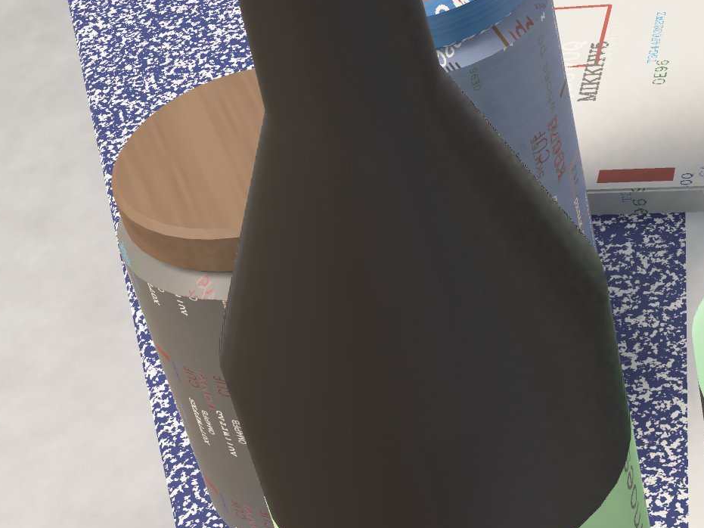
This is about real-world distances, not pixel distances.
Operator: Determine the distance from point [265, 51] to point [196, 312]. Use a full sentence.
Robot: The distance from point [265, 51] to point [196, 312] is 21.1 cm.
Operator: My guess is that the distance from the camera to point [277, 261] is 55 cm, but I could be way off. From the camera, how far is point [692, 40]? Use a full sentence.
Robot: The range from the camera to point [692, 40] is 74.5 cm.
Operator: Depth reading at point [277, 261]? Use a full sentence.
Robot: Along the camera's viewing axis, point [277, 261] is 34.3 cm out.
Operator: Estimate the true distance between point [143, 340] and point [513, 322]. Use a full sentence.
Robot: Between point [143, 340] and point [513, 322], the distance is 36.4 cm.
